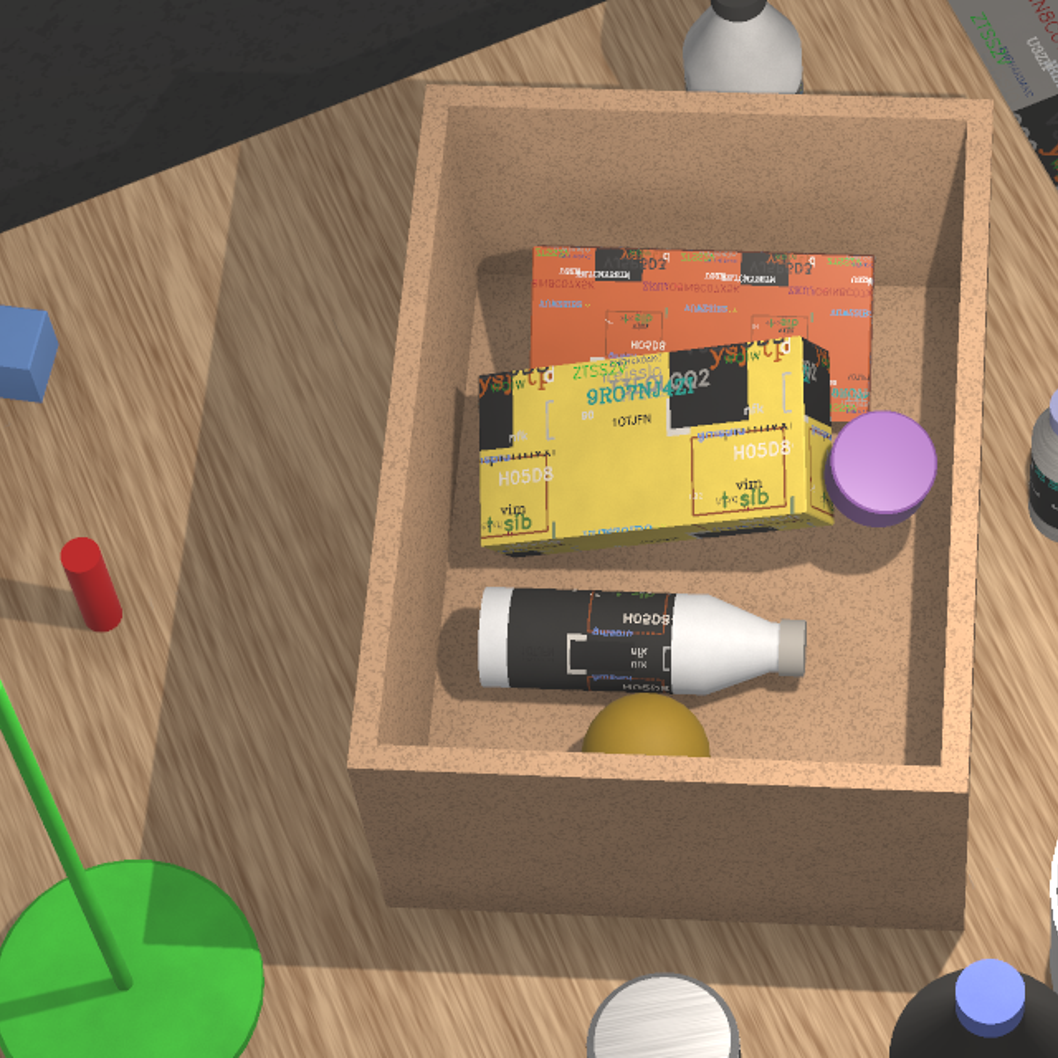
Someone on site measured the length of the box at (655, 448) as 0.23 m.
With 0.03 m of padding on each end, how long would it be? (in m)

0.29 m

